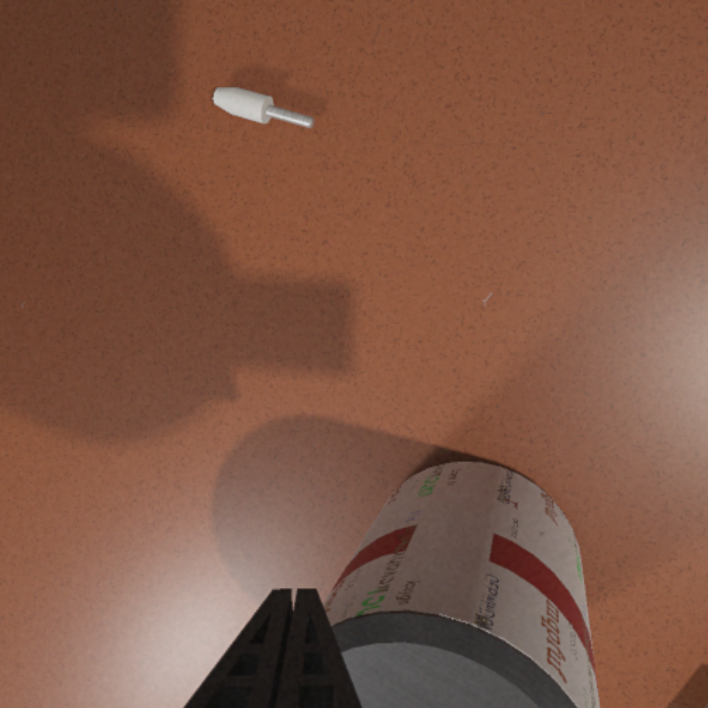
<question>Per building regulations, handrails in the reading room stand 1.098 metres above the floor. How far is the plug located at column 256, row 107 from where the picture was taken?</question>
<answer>Approx. 0.227 metres</answer>
